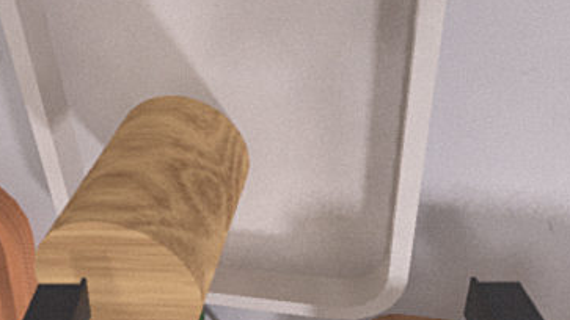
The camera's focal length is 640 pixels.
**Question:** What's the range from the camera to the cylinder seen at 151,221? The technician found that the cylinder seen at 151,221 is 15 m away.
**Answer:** About 15 cm, going by the photo. Is 15 m a typo?

